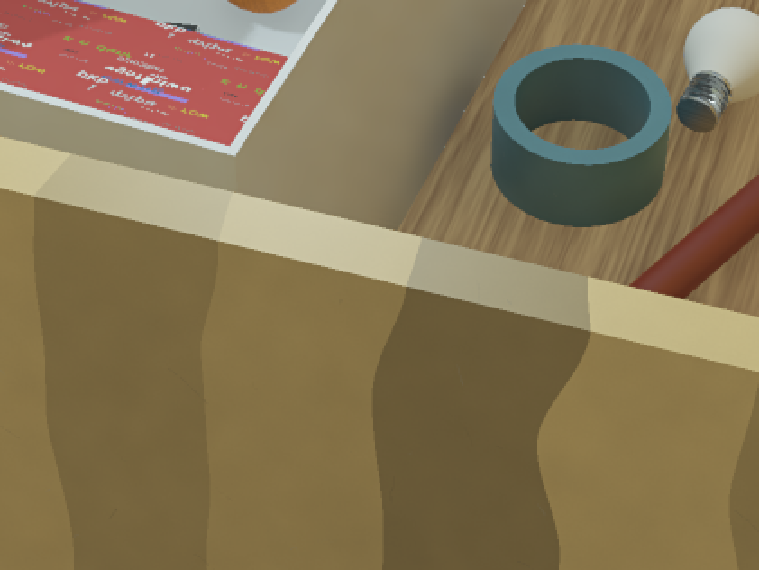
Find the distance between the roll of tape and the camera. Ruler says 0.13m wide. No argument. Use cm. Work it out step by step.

Real size = 13.0 cm (from the question)
Edge pixels: (493, 132), (668, 139)
Size in pixels = sqrt((668 - 493)**2 + (139 - 132)**2) = 175 px
Focal length ~ 2240 px
Distance = focal length * real size / size in pixels = 2240 * 13.0 / 175 = 166.4 cm
